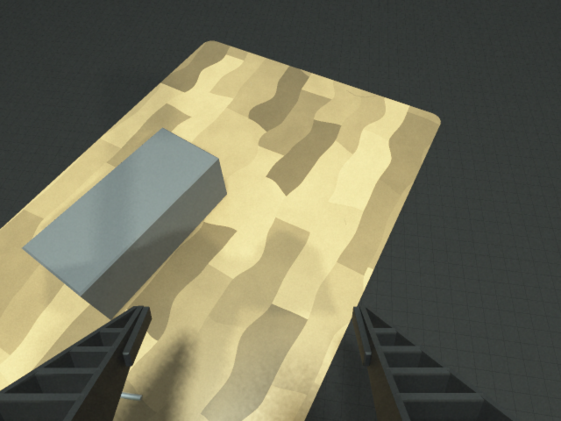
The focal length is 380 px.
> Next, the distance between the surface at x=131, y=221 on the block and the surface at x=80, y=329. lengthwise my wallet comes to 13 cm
7.4 cm
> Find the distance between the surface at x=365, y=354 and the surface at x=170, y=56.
35 cm
